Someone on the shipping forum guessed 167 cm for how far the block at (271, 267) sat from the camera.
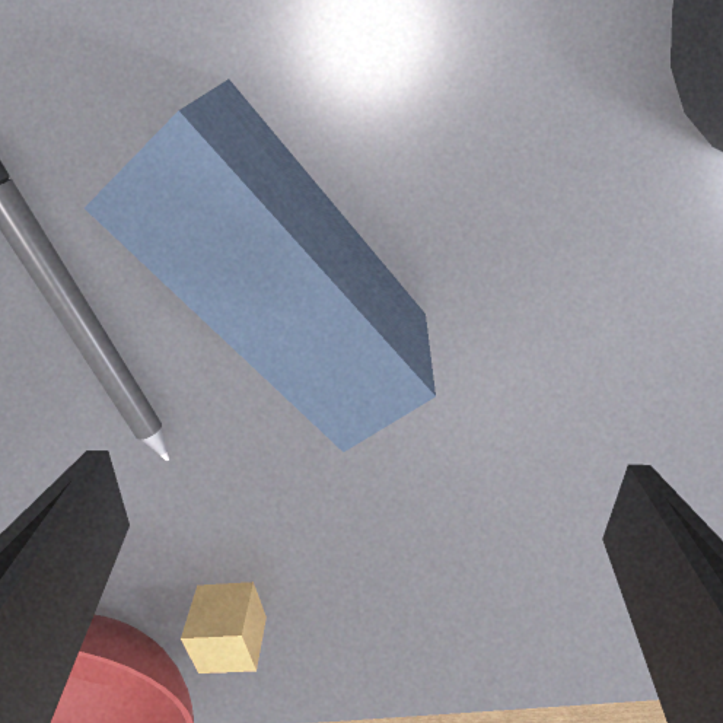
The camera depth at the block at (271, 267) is 13 cm.
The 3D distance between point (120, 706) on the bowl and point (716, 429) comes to 30 cm.
